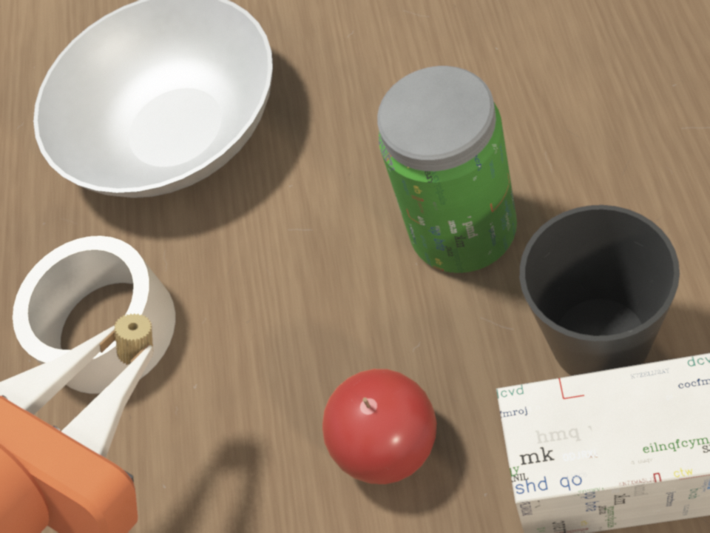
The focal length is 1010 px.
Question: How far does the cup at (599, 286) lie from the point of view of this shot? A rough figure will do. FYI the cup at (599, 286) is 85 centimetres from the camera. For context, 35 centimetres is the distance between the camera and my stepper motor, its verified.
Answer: 85 centimetres

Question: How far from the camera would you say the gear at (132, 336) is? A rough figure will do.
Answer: 76 centimetres

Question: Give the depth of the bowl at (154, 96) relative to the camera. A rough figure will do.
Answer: 109 centimetres

